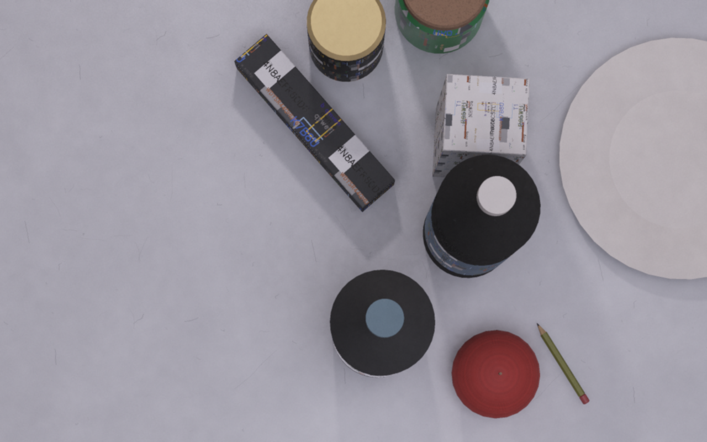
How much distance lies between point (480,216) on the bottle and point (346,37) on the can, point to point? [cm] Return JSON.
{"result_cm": 28}
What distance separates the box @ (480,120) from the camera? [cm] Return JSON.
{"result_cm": 141}
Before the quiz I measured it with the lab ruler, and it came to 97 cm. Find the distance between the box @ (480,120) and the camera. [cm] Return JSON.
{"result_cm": 97}
